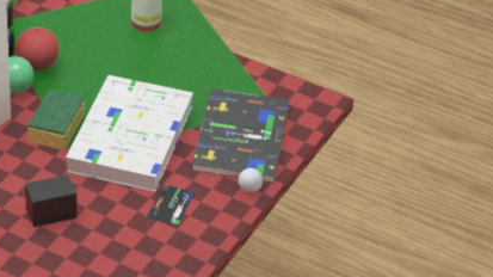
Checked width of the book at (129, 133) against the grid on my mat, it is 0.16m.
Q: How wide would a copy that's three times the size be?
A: It works out to 0.48m.
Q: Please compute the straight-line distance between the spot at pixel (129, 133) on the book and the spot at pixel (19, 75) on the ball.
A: 0.23m
